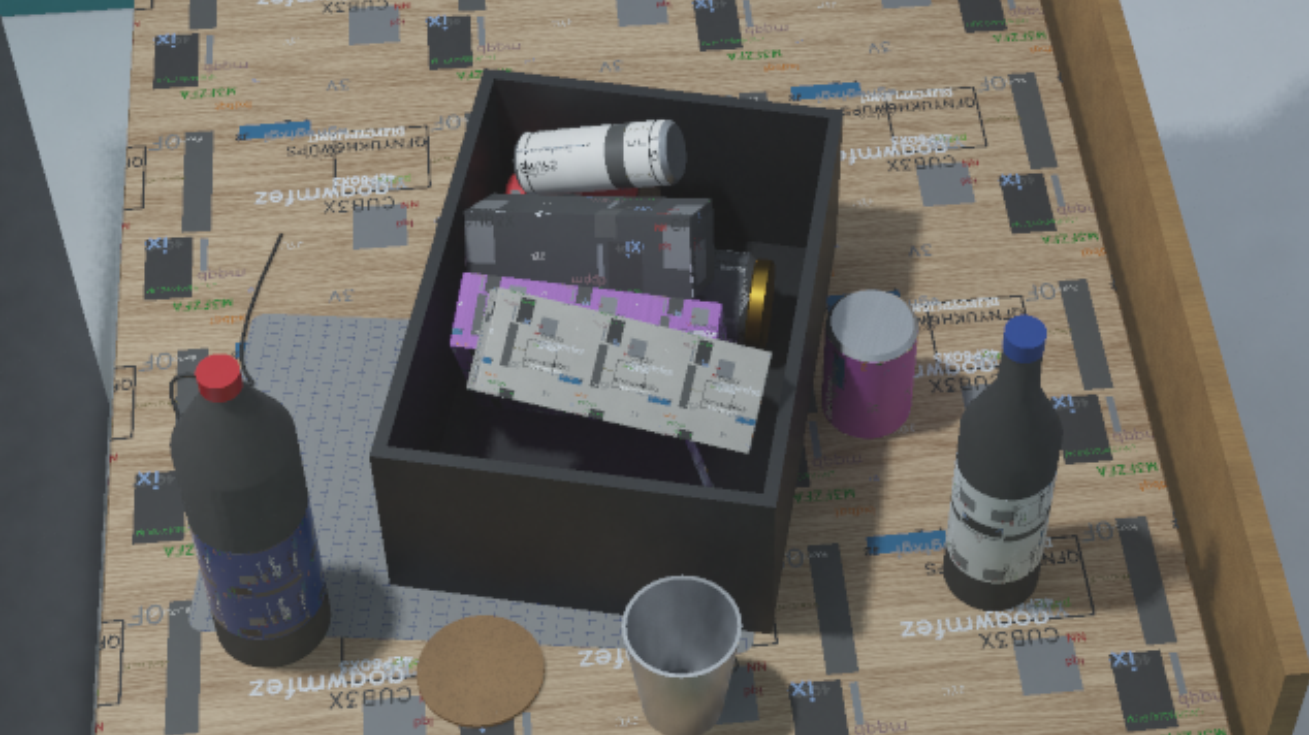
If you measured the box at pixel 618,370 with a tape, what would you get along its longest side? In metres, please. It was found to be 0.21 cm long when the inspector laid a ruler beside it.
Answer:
Roughly 0.21 m. The 0.21 cm figure must have the wrong number or unit.
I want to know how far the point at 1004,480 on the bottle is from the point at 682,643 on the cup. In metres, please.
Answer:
Around 0.28 m.
